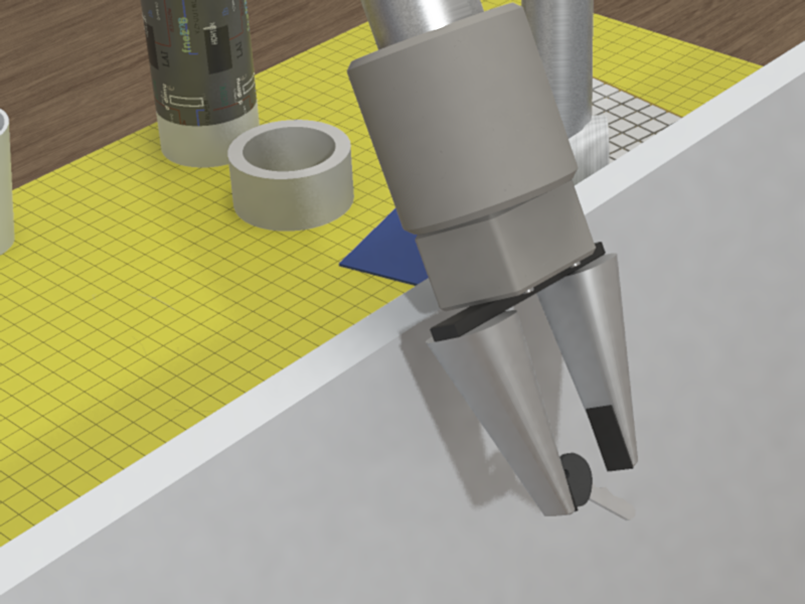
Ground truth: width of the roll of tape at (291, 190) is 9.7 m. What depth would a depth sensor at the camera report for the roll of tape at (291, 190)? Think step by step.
9.7 m can't be right, so I'll go by the picture.
True span: about 9.7 cm
Edge pixels: (231, 182), (351, 168)
Apparent span = sqrt((351 - 231)^2 + (182 - 168)^2) = 121 px
Focal length: about 1630 px
Depth = focal length * true span / apparent span = 1630 * 9.7 / 121 = 130.7 cm
